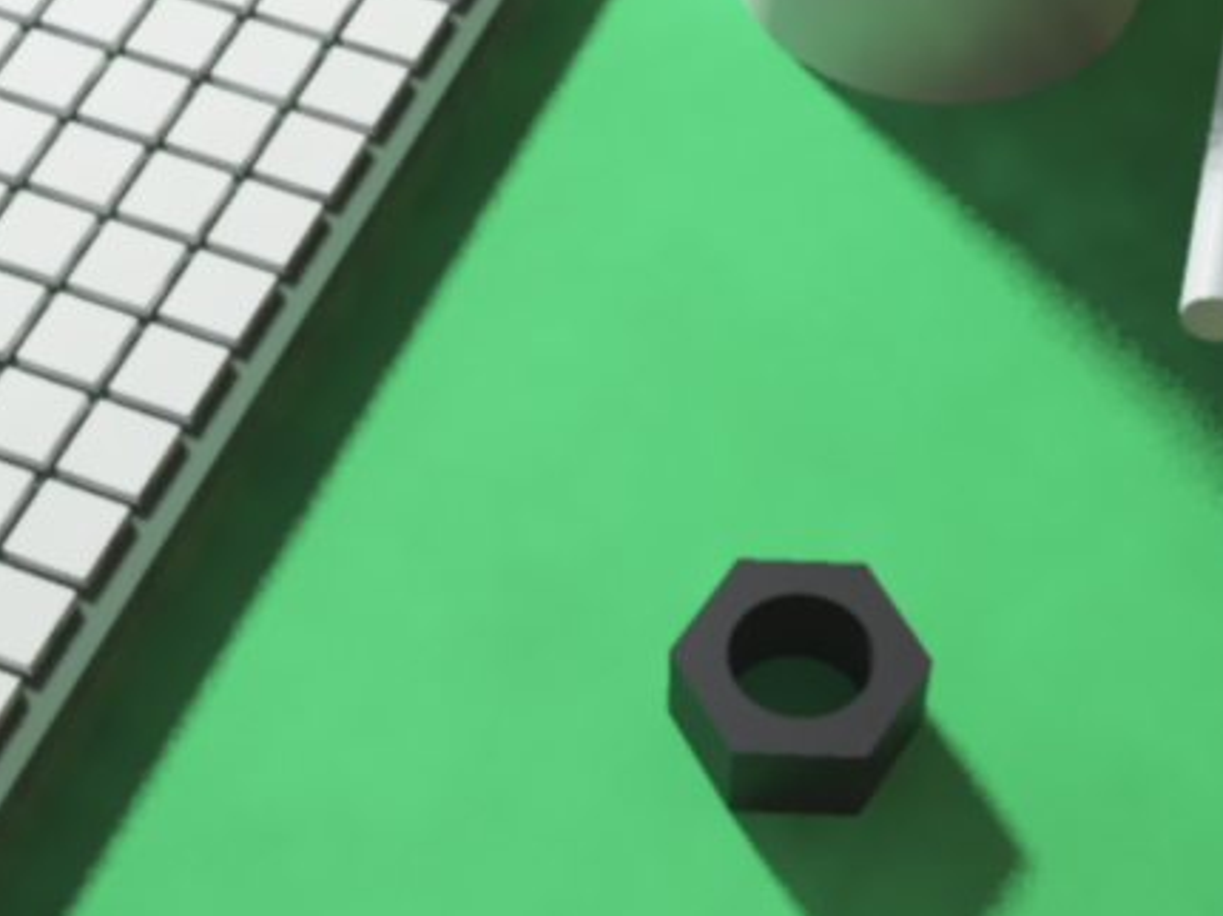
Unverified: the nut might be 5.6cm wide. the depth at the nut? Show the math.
True size ≈ 4.3 cm
Opposite edges: (668, 682), (927, 692)
Size in the image = √((927 − 668)² + (692 − 682)²) = 259 px
Focal length ≈ 2820 px
Depth = focal length × true size ÷ size in the image = 2820 × 4.3 ÷ 259 = 46.8 cm
